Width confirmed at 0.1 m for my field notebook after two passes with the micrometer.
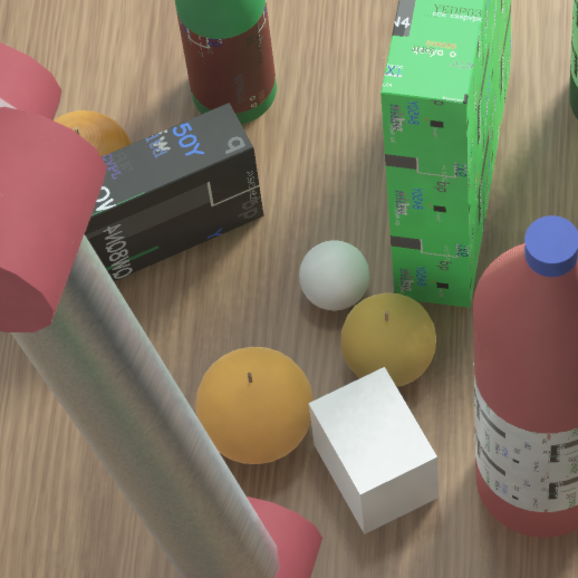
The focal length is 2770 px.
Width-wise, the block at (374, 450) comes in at 0.06 m.
